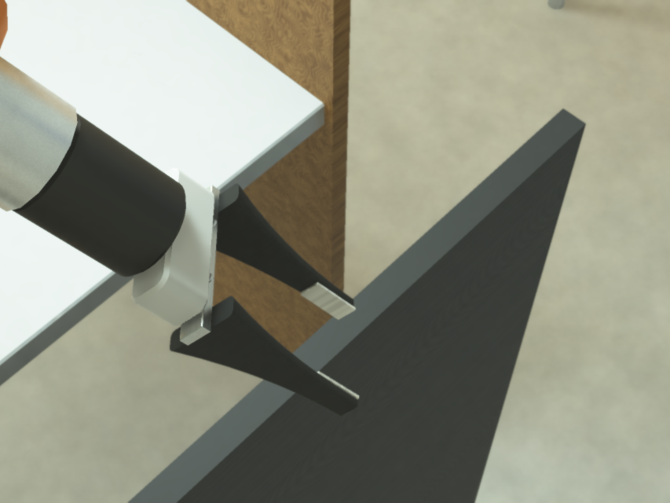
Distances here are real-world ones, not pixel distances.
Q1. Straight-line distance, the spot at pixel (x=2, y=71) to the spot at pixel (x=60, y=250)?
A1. ~481 mm

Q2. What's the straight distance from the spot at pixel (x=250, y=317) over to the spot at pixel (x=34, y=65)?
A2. ~589 mm

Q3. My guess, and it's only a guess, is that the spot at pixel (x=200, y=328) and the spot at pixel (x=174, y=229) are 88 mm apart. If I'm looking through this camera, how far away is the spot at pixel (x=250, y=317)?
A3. ~540 mm

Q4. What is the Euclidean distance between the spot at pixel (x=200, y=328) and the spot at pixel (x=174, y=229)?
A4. ~46 mm

